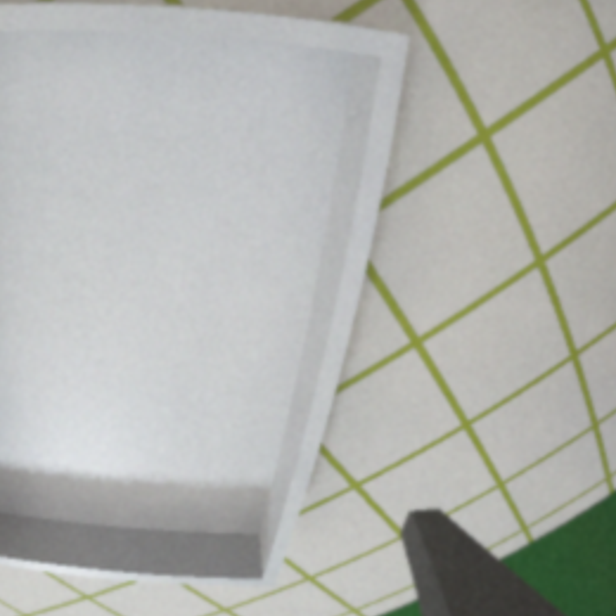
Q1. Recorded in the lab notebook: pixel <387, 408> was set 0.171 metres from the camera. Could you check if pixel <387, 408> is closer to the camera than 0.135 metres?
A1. nope

